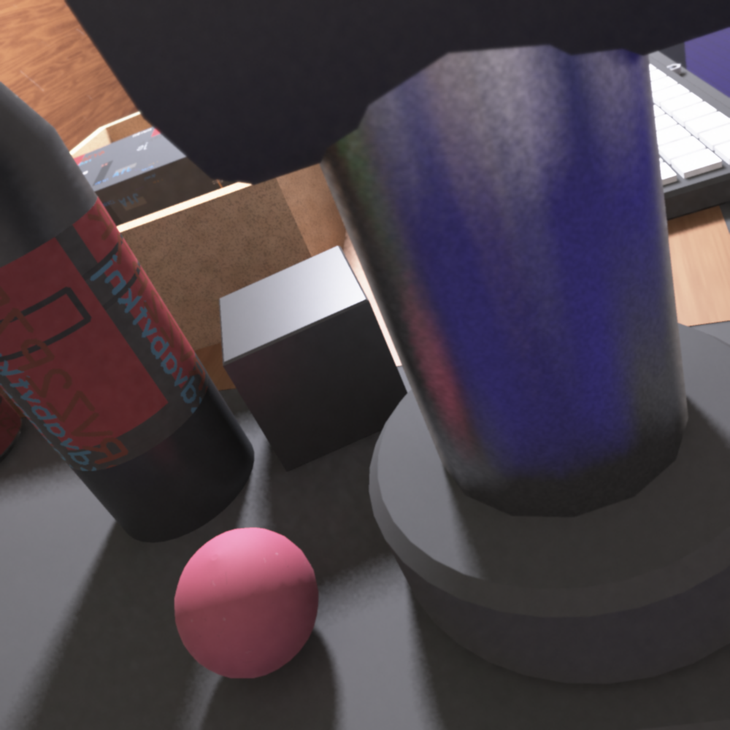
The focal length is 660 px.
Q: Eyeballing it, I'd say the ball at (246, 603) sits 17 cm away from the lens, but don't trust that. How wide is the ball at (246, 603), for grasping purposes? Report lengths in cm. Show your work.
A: Depth ≈ 17.5 cm
Edges: (174, 602), (317, 602)
Span in the image = 317 − 174 = 143 px
Actual span = depth × span in the image / focal length = 17.5 × 143 / 660 = 3.8 cm
